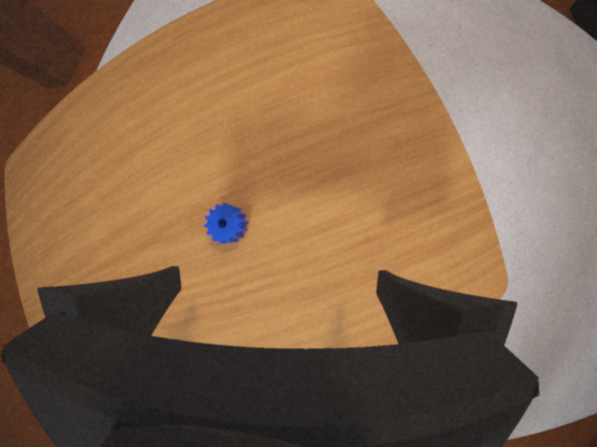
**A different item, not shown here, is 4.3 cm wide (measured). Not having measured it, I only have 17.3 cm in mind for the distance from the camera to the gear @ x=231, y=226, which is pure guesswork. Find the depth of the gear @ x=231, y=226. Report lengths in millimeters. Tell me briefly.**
The distance from the camera to the gear @ x=231, y=226 is 194 millimeters.

